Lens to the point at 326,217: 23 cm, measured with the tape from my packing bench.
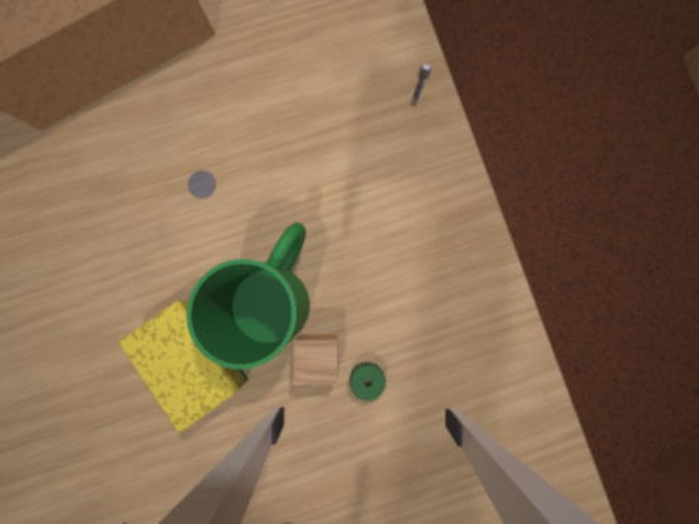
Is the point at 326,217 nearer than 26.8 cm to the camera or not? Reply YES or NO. YES
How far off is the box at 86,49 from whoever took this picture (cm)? 19.9
